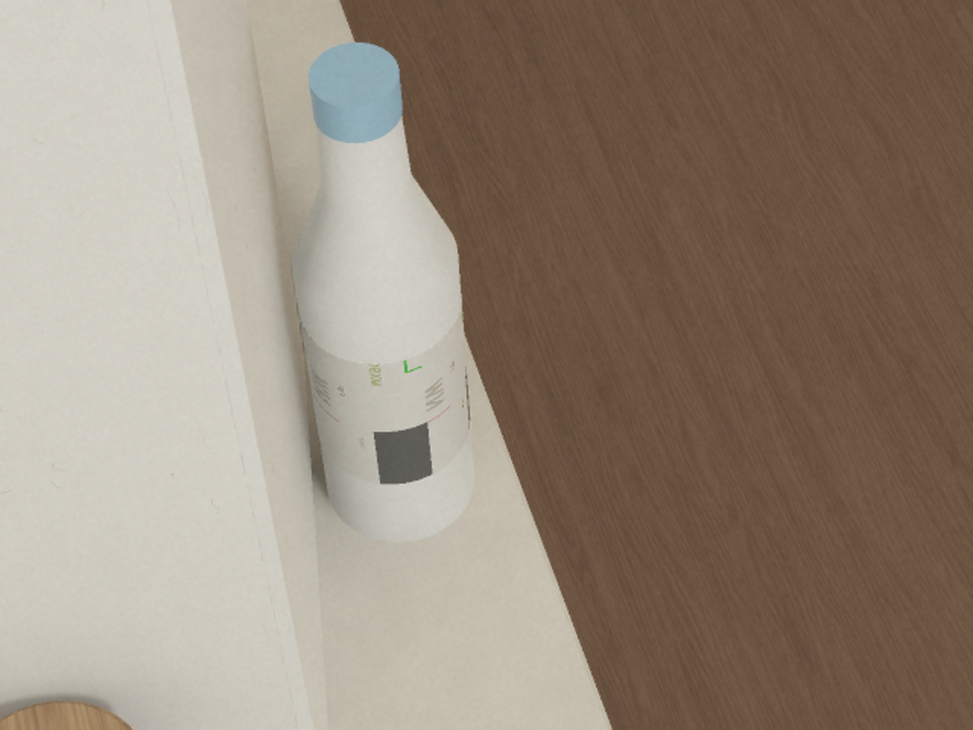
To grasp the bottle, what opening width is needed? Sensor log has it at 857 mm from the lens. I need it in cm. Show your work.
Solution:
Distance ≈ 85.7 cm (as stated)
Endpoints: (298, 302), (459, 282)
Size in the image = √((459 − 298)² + (302 − 282)²) = 162 px
Focal length ≈ 2300 px
Physical size = distance × size in the image ÷ focal length = 85.7 × 162 ÷ 2300 = 6.0 cm
